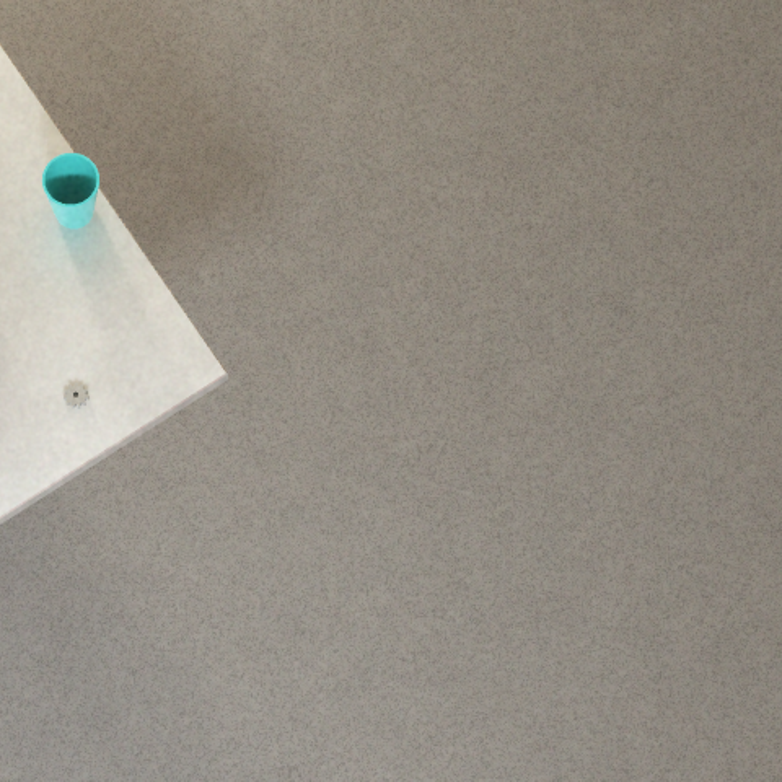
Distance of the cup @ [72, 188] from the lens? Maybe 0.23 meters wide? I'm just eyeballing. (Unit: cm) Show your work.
Real span ≈ 6.2 cm
Edges: (44, 190), (96, 190)
Apparent span = 96 - 44 = 52 px
Focal length ≈ 2530 px
Distance from the camera = focal length × real span / apparent span = 2530 × 6.2 / 52 = 301.7 cm
